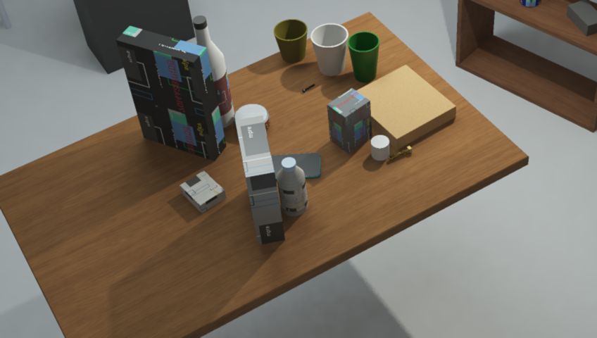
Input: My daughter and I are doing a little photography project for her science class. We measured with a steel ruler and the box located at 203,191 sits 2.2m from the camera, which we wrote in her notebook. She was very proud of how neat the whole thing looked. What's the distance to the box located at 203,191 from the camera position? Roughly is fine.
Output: 2.2m
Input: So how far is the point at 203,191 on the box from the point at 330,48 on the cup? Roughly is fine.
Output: 0.5m
